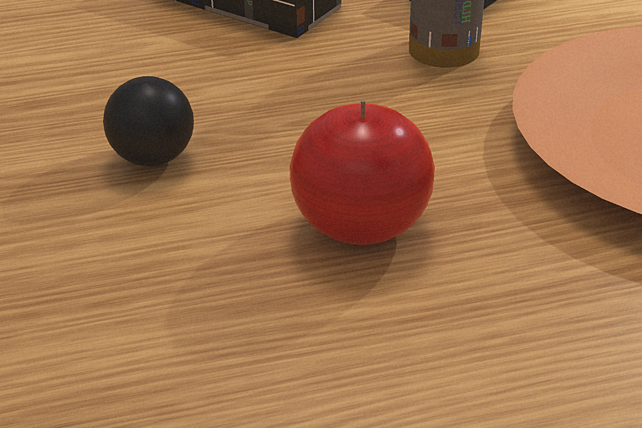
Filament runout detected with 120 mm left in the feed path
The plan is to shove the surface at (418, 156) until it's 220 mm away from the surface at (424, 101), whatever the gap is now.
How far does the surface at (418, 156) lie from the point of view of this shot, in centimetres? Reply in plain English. Roughly 59.4 centimetres.
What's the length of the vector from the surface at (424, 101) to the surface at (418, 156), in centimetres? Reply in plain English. About 17.1 centimetres.
